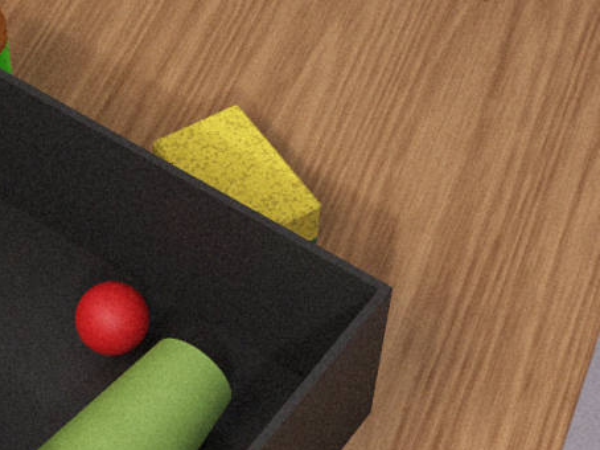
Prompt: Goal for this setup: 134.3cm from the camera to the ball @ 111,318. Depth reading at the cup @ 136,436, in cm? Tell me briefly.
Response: The distance between the lens and the cup @ 136,436 is 88.5cm.

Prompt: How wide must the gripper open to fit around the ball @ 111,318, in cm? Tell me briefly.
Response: Width-wise, the ball @ 111,318 comes in at 4.1cm.

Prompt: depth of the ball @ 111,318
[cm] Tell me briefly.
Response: The ball @ 111,318 has a depth from the camera of 96.3cm.

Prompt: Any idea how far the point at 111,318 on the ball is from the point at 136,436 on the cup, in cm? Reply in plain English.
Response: Straight-line distance, the point at 111,318 on the ball to the point at 136,436 on the cup: 10cm.

